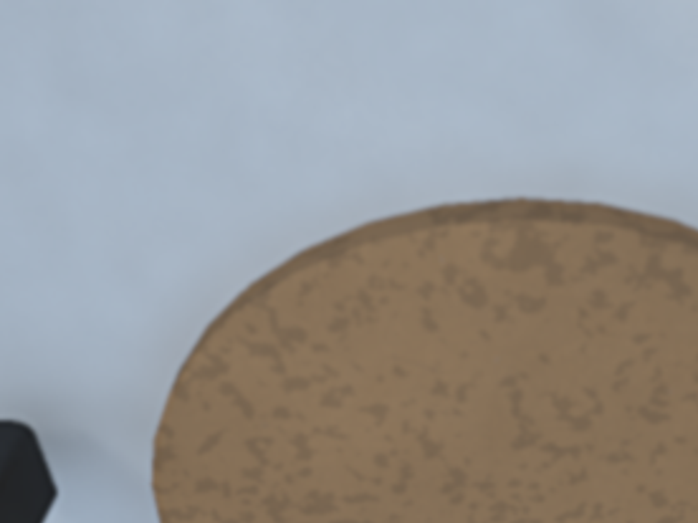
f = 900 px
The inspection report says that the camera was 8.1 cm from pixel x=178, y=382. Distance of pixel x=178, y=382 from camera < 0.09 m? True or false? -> true
